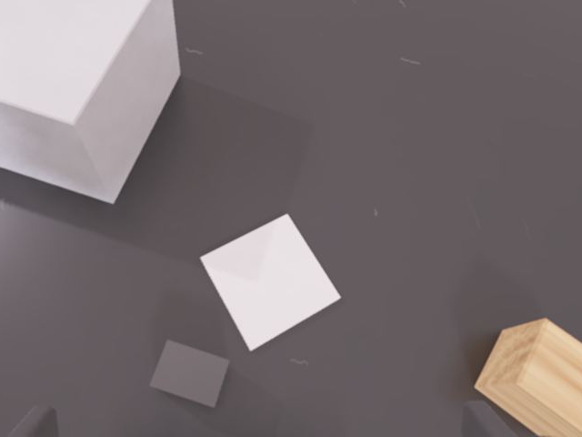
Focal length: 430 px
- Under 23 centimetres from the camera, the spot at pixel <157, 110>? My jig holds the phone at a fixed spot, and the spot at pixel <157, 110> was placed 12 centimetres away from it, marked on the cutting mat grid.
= Yep.
